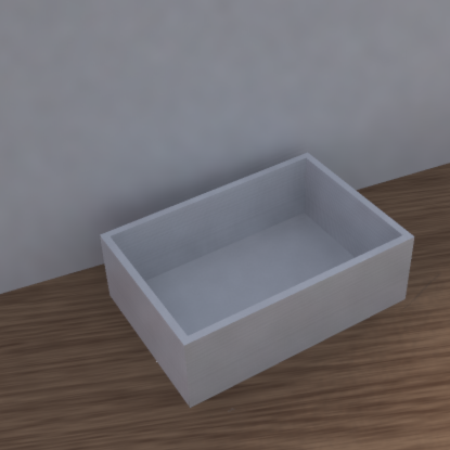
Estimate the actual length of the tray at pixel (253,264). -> The true length of the tray at pixel (253,264), not its pixel size, is 12.1 cm.
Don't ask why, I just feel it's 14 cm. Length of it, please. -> The longest visible dimension of the tray at pixel (253,264) is 12.1 cm.
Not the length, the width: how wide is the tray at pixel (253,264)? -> The physical width of the tray at pixel (253,264) comes out to 8.6 cm.
